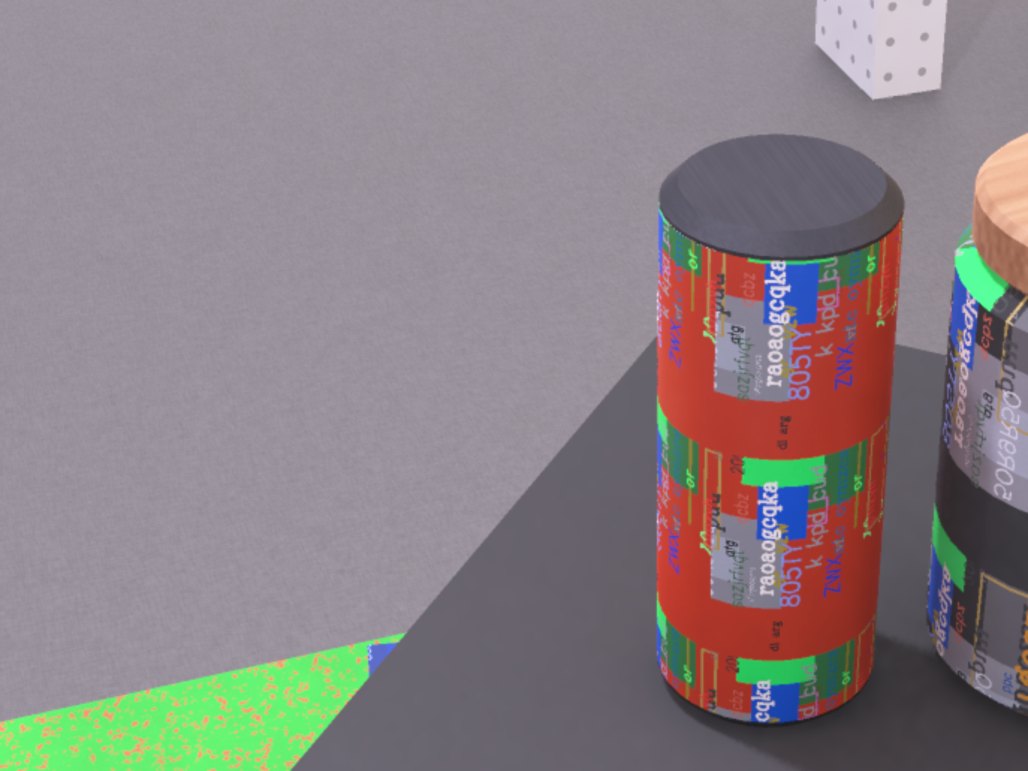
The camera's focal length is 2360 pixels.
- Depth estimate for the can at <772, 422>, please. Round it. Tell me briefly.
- 0.51 m from the camera.
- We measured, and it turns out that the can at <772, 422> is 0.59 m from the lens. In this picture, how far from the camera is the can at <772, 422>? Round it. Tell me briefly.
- The depth is 0.59 m.
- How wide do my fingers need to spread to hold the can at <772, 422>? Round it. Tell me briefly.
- 0.06 m
